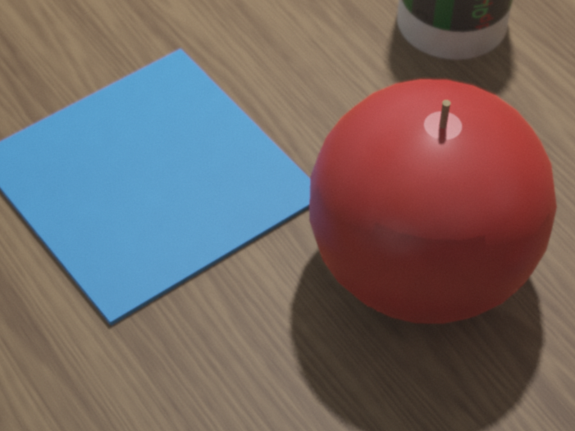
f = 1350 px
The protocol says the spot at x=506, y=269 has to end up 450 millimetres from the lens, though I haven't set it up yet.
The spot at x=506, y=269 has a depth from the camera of 419 millimetres.
